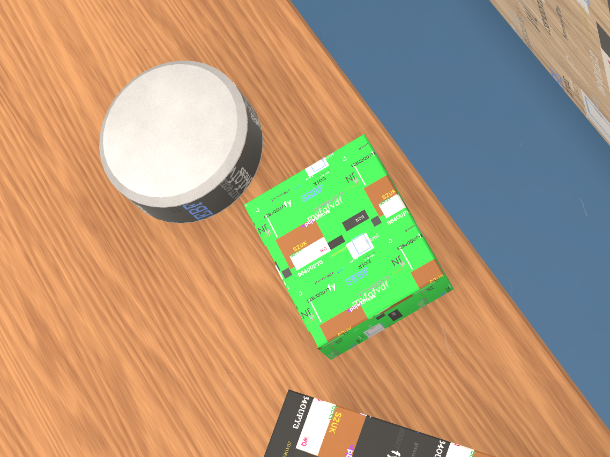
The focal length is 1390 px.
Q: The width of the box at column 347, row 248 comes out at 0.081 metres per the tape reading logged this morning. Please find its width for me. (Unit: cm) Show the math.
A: Physical size: about 8.1 cm (your figure)
No estimate is needed, so the answer is 8.1 cm.
